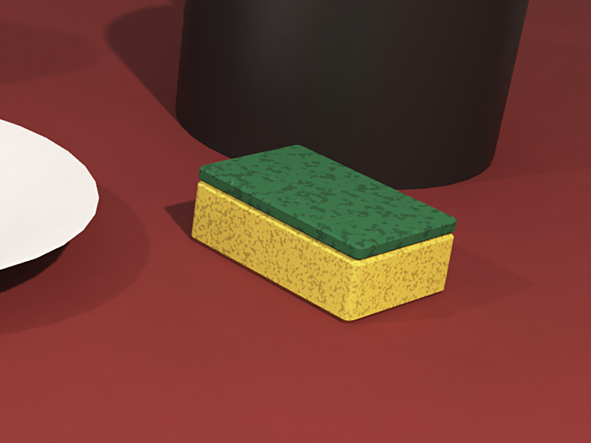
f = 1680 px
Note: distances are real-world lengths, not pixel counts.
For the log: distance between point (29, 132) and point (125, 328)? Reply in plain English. I'd say 14 centimeters.
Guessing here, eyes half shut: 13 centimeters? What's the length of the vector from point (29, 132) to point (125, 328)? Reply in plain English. roughly 14 centimeters
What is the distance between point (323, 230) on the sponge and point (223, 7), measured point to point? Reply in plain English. Somewhere around 17 centimeters.
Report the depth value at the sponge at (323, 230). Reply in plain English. Around 65 centimeters.
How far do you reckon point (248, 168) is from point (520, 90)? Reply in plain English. That's roughly 31 centimeters.
